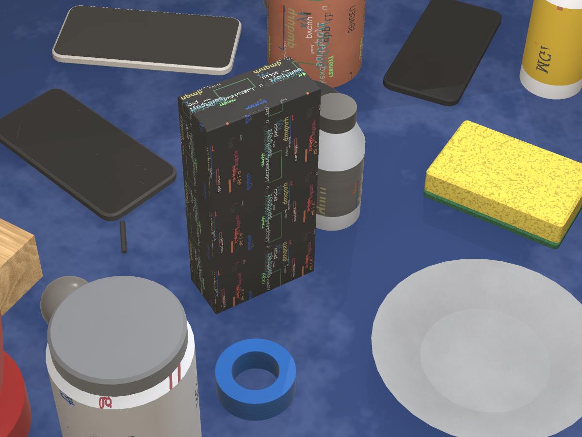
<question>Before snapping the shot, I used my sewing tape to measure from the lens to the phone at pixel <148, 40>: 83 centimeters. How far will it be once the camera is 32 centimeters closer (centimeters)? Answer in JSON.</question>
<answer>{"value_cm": 51}</answer>
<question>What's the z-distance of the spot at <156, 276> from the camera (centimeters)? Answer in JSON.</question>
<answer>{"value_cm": 68.4}</answer>
